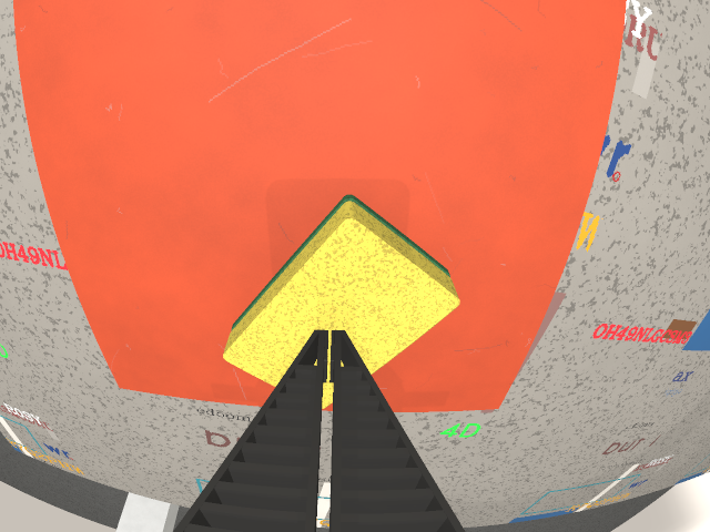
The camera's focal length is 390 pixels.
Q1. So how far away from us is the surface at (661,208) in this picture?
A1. 162mm

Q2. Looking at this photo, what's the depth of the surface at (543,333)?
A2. 206mm

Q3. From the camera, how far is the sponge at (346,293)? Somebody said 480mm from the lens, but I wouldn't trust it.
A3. 153mm

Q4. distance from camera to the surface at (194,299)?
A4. 185mm

